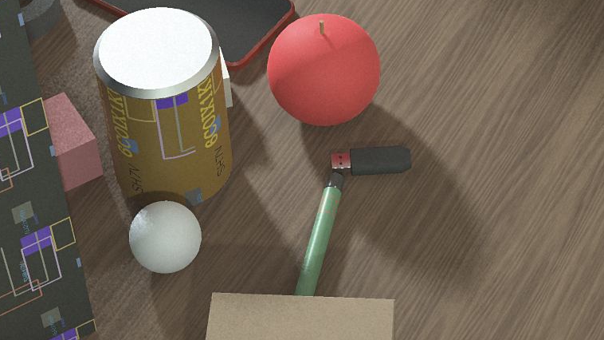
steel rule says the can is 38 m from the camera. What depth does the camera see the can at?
Roughly 37.7 inches. The 38 m figure must have the wrong number or unit.
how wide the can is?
Around 2.8 inches across.
